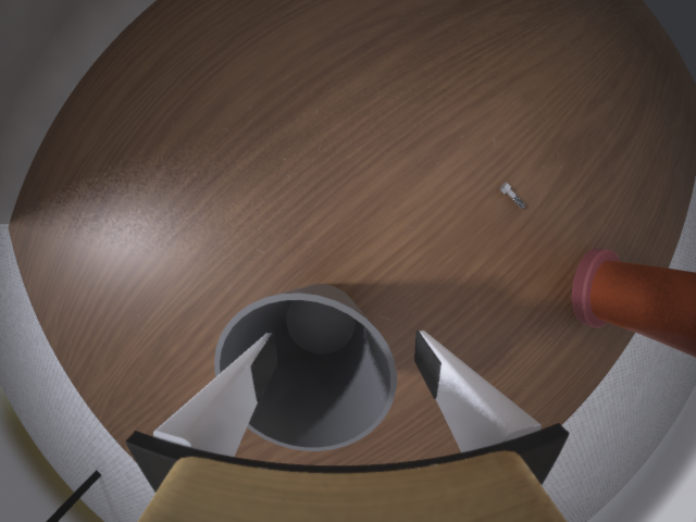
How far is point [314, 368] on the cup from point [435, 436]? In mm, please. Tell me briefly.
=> Around 160mm, point to point.
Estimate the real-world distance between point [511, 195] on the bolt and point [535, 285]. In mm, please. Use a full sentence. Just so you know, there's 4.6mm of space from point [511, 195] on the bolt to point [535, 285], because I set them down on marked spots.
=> Roughly 92mm. The 4.6mm figure must have the wrong number or unit.
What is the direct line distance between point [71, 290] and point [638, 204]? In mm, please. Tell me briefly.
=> Approximately 773mm.
